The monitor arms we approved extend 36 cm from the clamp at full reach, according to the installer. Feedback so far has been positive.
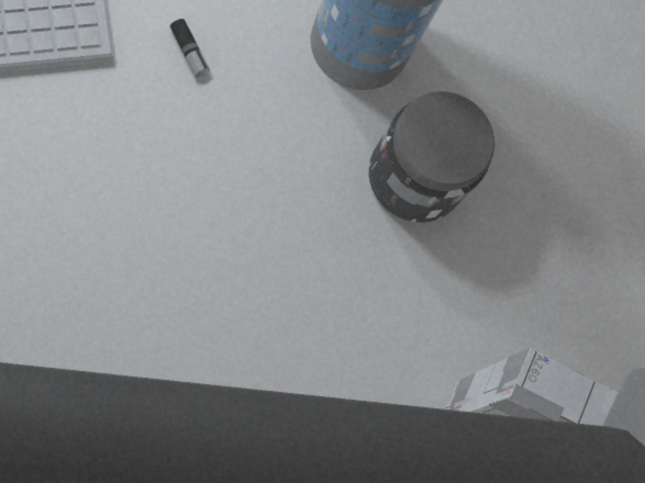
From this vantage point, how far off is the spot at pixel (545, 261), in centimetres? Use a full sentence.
Measured from the camera, the spot at pixel (545, 261) is 93 cm away.

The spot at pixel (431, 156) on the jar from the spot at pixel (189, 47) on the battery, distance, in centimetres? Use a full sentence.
In the real scene, the spot at pixel (431, 156) on the jar and the spot at pixel (189, 47) on the battery are separated by 23.1 cm, point to point.

